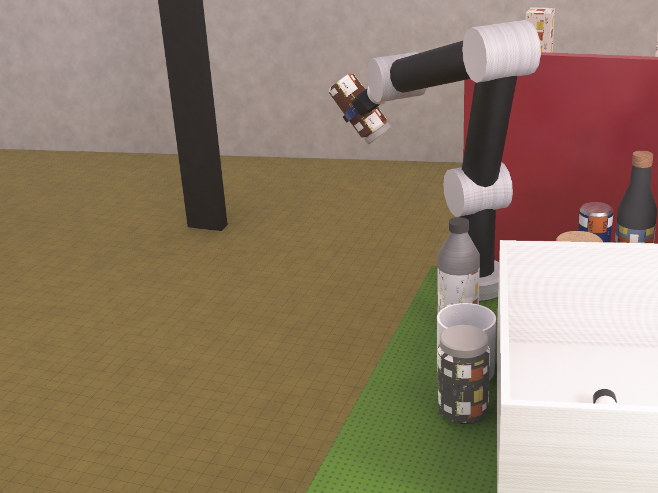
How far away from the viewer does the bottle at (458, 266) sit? 4.6 feet
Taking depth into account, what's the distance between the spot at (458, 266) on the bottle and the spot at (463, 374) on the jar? 0.7 feet
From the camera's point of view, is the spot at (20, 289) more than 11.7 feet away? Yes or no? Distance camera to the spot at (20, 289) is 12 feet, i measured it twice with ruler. yes
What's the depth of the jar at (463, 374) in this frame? 4.2 feet
